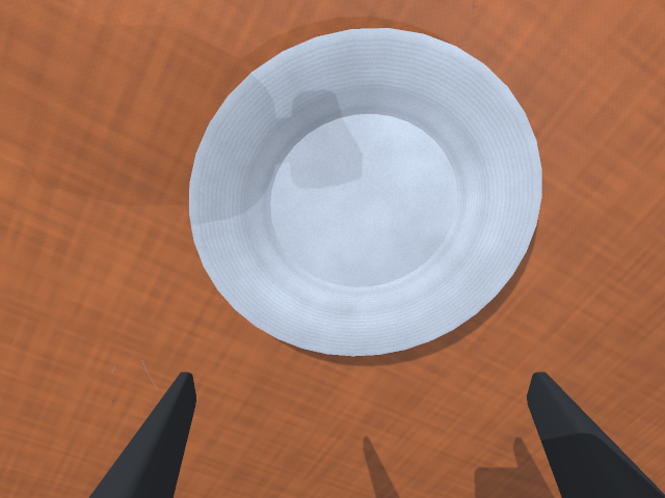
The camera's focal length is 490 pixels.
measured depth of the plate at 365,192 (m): 0.217
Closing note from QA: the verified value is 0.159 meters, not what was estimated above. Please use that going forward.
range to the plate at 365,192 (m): 0.159
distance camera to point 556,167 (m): 0.162
